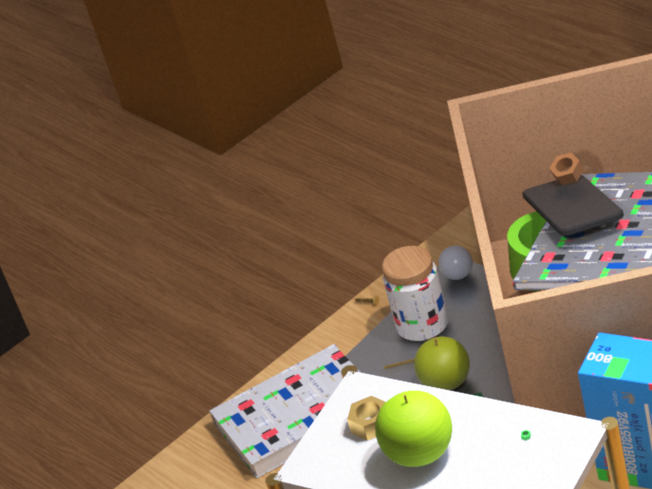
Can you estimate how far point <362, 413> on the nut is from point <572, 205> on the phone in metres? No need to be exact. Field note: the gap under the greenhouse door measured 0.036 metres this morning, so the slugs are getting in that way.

0.4

